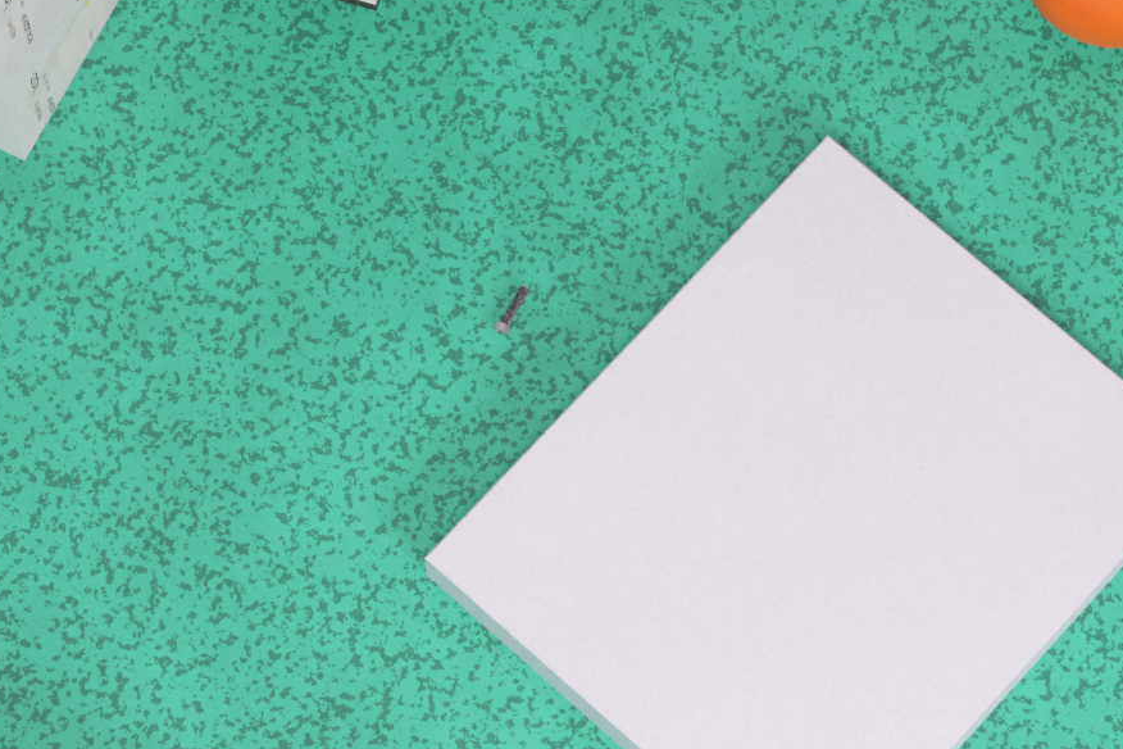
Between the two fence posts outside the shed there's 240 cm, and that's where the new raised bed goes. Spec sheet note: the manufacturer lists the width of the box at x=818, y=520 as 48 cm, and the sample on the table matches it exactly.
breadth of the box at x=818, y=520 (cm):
48
